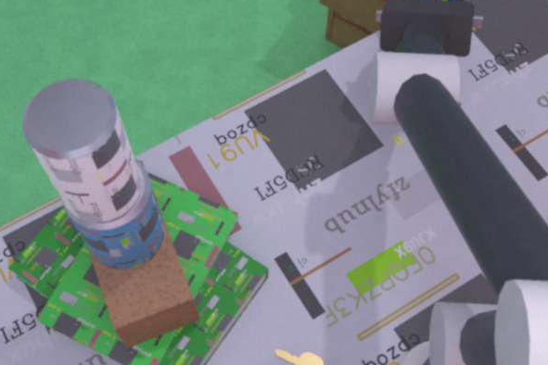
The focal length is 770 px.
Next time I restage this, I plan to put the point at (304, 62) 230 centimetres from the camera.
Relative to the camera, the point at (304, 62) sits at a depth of 196.4 centimetres.
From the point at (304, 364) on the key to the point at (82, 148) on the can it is 38.9 centimetres.
